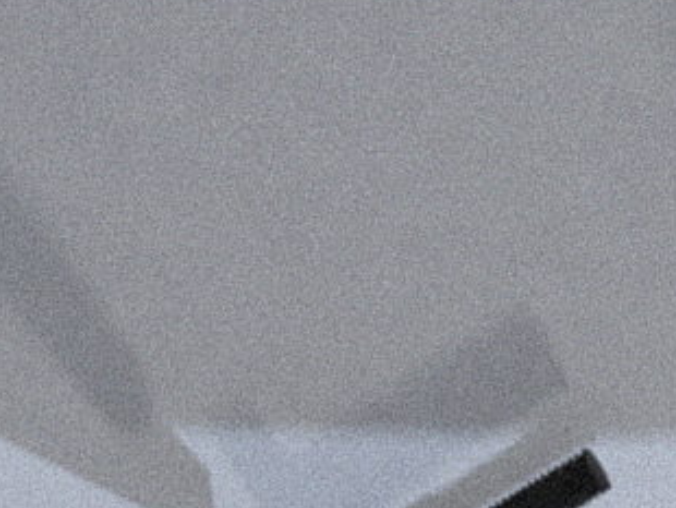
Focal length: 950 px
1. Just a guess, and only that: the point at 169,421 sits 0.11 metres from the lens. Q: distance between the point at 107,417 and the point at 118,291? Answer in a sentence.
Taking depth into account, the point at 107,417 and the point at 118,291 are 0.017 metres apart.
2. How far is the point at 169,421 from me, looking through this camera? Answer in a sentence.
Relative to the camera, the point at 169,421 sits at a depth of 0.124 metres.
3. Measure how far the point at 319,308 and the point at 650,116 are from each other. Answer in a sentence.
Measured in 3D, the distance from the point at 319,308 to the point at 650,116 is 0.045 metres.
